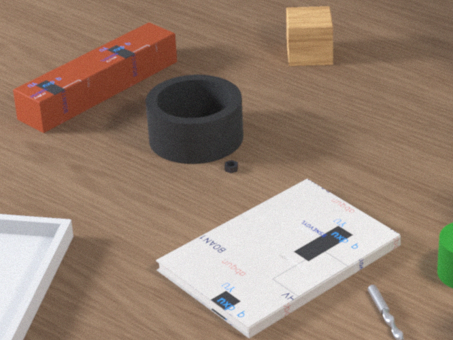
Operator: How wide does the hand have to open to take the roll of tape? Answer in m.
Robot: 0.09
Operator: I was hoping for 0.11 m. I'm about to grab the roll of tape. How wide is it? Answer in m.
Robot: 0.09
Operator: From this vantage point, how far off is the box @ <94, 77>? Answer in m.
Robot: 1.4
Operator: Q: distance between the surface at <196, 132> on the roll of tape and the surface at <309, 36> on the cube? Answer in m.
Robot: 0.23
